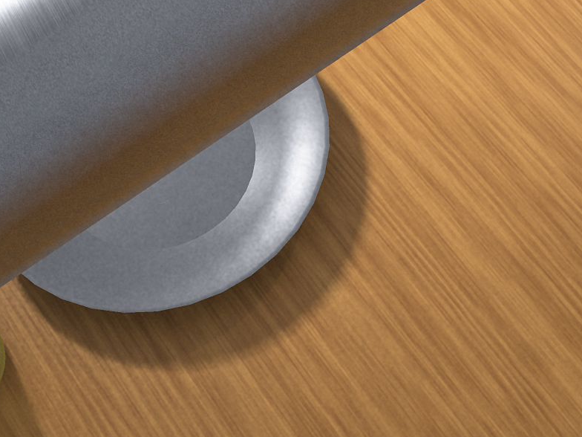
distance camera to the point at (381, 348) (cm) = 67
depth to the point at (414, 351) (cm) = 67
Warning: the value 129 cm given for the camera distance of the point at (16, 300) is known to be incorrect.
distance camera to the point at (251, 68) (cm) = 26
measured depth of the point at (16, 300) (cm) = 70
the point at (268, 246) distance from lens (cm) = 68
